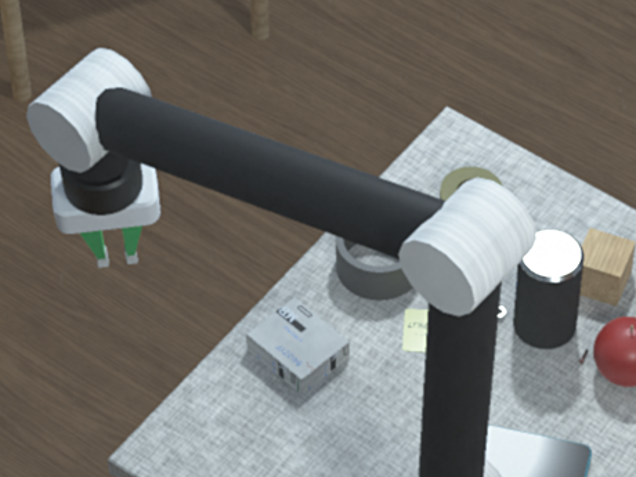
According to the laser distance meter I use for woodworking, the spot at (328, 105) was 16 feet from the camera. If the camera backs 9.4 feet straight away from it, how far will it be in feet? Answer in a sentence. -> That comes to 25.4 feet.
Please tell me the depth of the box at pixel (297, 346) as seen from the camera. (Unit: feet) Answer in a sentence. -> The camera is separated from the box at pixel (297, 346) by 10.8 feet.
